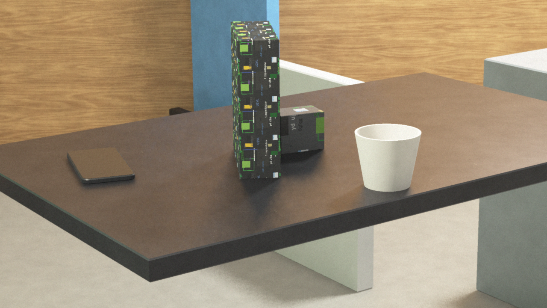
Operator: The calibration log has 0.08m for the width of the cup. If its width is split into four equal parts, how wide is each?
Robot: 0.02m.
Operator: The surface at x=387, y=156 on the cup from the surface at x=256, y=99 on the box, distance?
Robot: Around 0.21m.
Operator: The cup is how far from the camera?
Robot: Around 1.7m.
